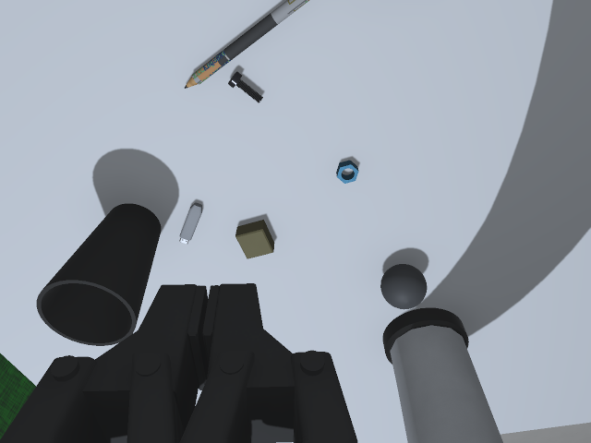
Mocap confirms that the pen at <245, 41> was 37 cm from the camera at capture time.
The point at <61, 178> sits 46 cm from the camera.
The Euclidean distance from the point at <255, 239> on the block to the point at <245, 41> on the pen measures 21 cm.
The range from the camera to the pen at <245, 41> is 37 cm.
